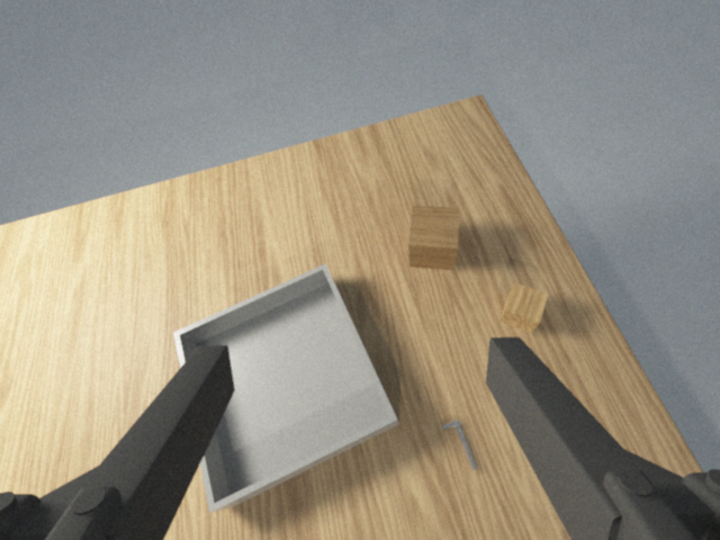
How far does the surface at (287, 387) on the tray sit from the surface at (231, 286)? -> 13.2 cm
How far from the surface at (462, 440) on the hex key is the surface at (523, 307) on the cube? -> 12.3 cm
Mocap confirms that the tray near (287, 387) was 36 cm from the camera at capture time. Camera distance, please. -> 36 cm
